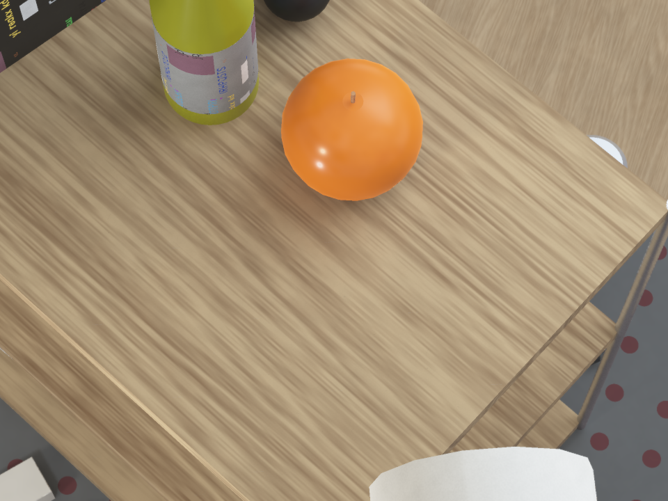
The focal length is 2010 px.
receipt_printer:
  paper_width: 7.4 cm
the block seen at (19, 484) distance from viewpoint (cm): 153.8
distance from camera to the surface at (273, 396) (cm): 111.8
